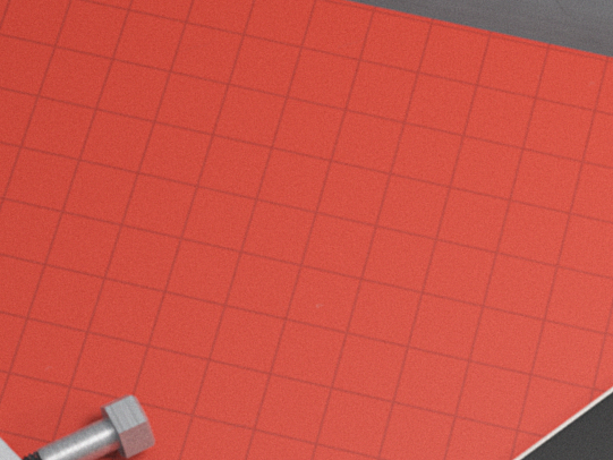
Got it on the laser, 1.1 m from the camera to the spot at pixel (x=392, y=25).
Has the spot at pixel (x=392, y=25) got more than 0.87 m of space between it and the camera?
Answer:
yes
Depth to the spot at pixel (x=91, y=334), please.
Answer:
1.04 m
